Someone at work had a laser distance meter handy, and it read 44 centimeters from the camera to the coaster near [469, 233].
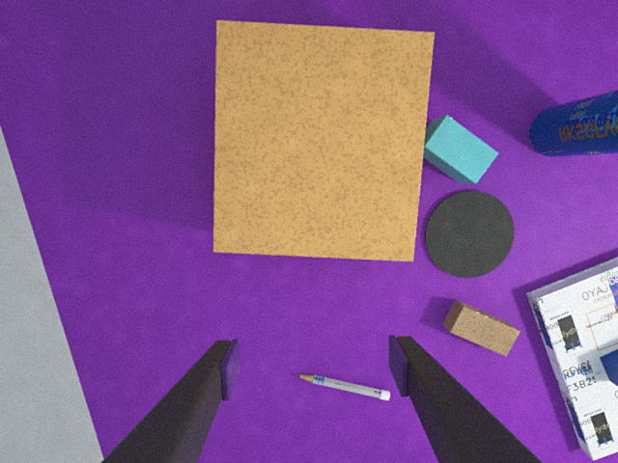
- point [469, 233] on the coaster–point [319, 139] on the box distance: 21.4 centimeters
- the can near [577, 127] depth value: 34.7 centimeters
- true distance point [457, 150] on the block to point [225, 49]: 23.2 centimeters
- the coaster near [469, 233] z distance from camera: 44 centimeters
